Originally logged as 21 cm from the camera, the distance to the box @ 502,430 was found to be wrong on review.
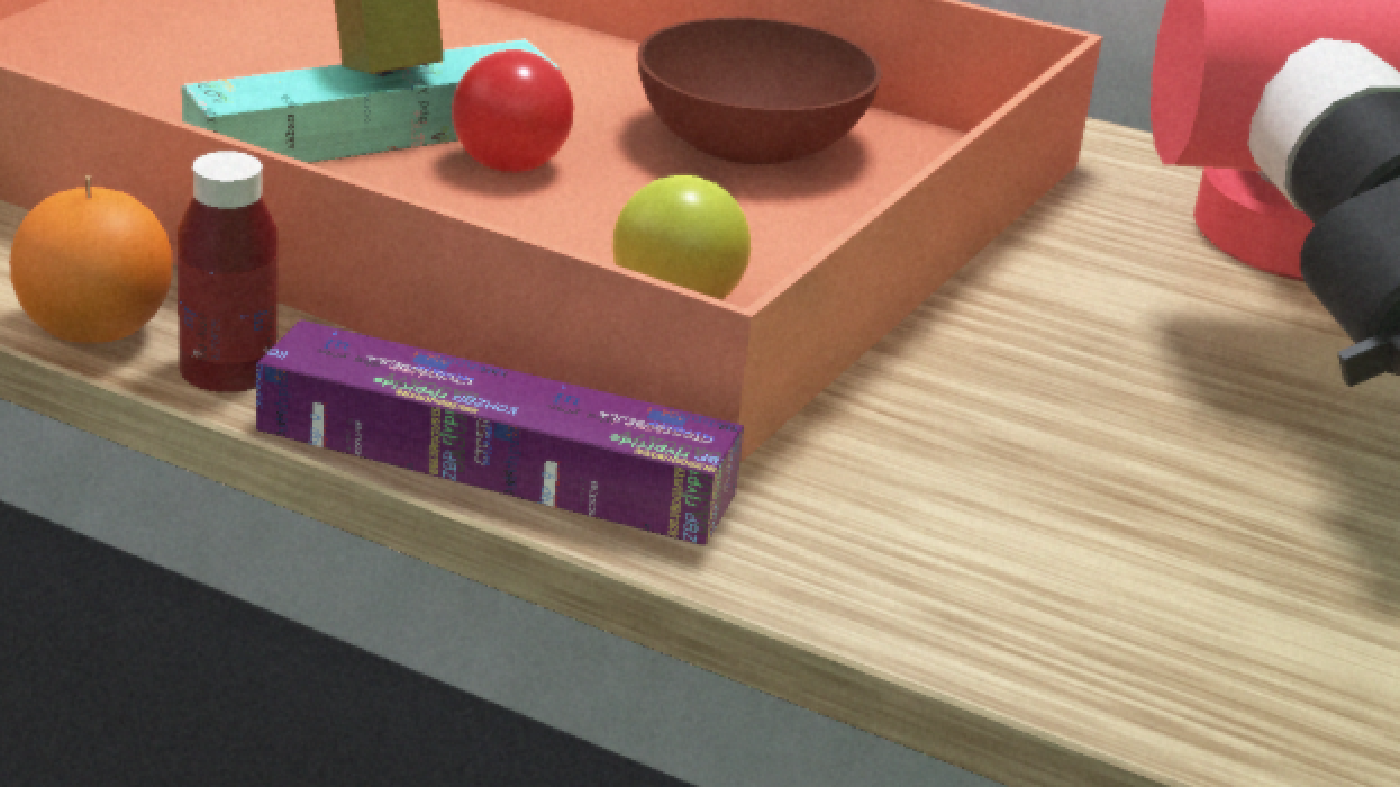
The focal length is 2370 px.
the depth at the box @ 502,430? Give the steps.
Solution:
Real span ≈ 5.1 cm
Edge pixels: (481, 487), (510, 371)
Span in pixels = √((510 − 481)² + (487 − 371)²) = 120 px
Distance from the camera = focal length × real span / span in pixels = 2370 × 5.1 / 120 = 100.7 cm
